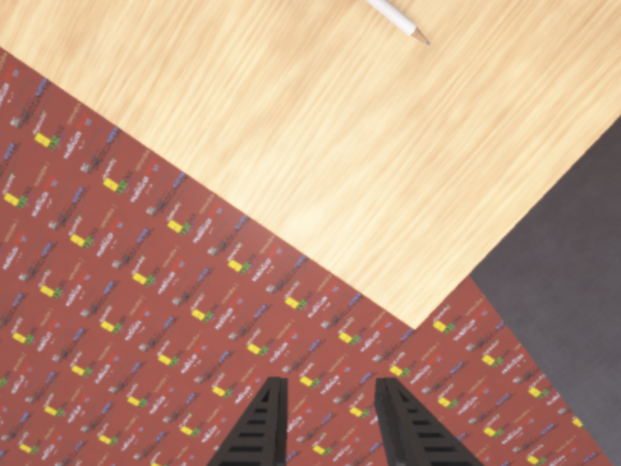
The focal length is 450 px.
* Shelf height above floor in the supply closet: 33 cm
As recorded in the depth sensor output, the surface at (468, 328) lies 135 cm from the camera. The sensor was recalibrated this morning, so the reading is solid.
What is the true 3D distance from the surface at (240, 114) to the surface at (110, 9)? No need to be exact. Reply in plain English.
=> It comes to 11 cm.
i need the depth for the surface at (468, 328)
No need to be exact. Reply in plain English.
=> The depth is 135 cm.
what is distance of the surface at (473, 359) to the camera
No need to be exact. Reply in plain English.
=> 139 cm.
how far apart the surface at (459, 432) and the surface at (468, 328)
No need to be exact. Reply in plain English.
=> It comes to 39 cm.
